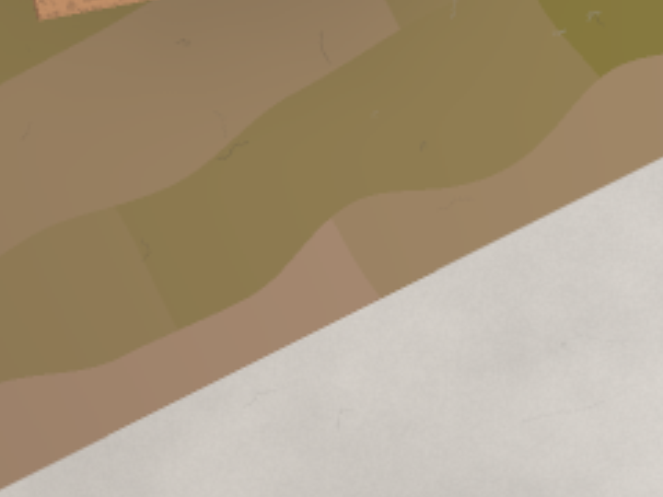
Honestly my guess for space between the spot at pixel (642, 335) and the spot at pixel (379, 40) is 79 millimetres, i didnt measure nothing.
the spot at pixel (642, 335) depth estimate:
271 millimetres
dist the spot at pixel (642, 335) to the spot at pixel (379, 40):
82 millimetres
